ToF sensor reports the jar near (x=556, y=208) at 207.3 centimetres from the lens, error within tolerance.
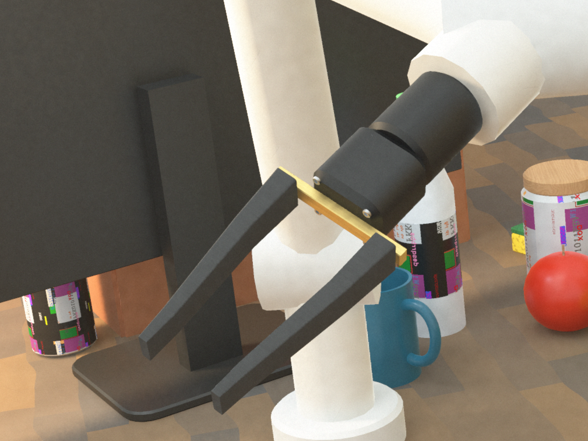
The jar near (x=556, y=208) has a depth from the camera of 207.3 centimetres.
